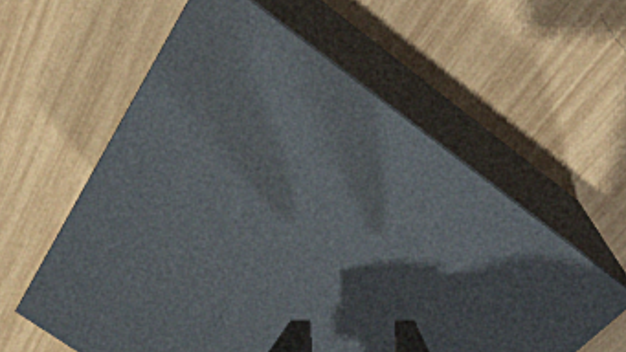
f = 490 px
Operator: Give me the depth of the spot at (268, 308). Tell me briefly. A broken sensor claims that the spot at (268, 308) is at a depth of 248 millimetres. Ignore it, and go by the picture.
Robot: In camera coordinates, the spot at (268, 308) has a depth of 195 millimetres.
